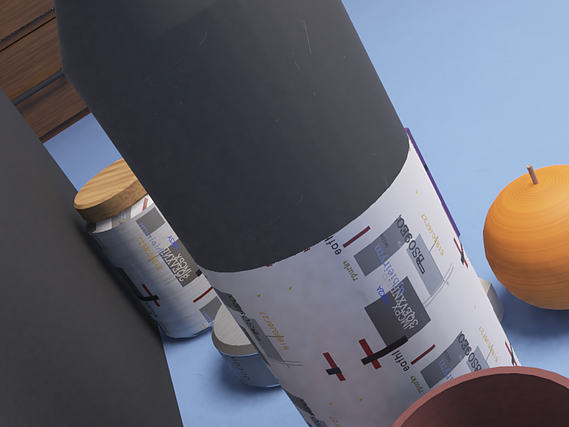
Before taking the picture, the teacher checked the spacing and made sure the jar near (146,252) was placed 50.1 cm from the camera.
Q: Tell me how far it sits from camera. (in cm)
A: No need to estimate: it's 50.1 cm.
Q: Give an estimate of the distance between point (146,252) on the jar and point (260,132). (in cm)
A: 30.2 cm
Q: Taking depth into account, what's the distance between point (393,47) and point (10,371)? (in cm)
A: It comes to 65.5 cm.
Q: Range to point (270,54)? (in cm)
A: 21 cm from the camera.
